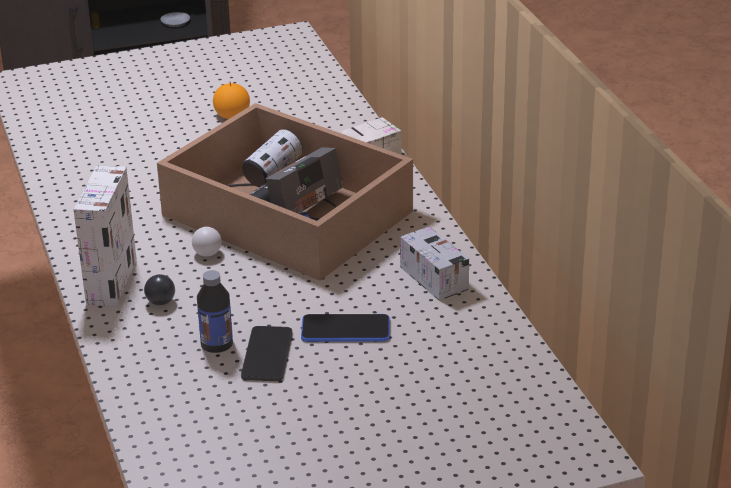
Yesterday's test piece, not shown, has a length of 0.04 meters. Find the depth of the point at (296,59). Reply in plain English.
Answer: Approximately 3.87 meters.
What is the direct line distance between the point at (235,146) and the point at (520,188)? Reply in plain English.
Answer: About 0.61 meters apart.
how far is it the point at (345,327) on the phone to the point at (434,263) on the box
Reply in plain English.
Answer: About 0.21 meters apart.
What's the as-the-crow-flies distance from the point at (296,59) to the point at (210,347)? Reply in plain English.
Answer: Just about 1.14 meters.
